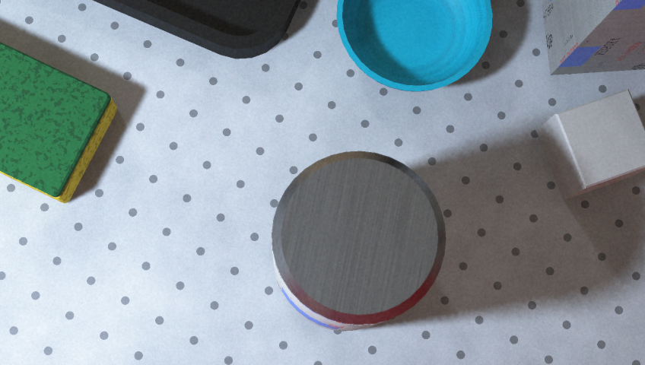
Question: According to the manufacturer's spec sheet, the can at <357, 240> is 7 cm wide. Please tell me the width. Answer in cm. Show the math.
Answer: Physical size = 7.0 cm (your figure)
There's nothing to calculate: the width is 7.0 cm.
